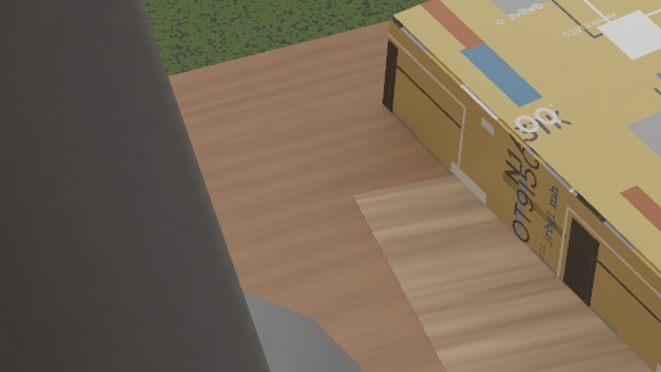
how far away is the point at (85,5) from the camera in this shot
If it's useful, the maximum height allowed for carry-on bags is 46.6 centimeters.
That's 62.1 centimeters.
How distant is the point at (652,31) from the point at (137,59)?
37.6 centimeters
